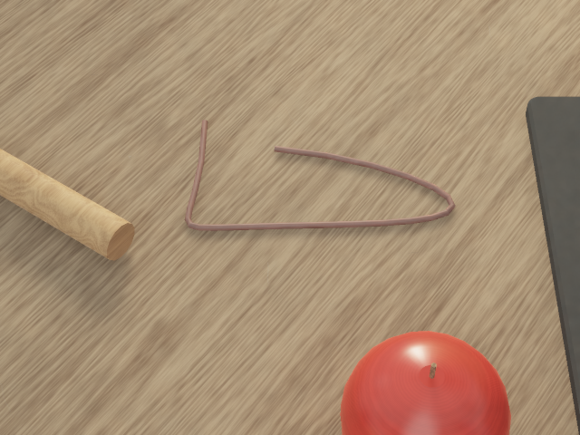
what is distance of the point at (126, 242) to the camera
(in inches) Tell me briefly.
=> The point at (126, 242) sits about 24.5 in away.
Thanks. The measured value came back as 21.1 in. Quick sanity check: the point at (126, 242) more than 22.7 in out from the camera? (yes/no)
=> No.
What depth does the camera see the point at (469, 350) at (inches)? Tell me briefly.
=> That's 17.1 in.
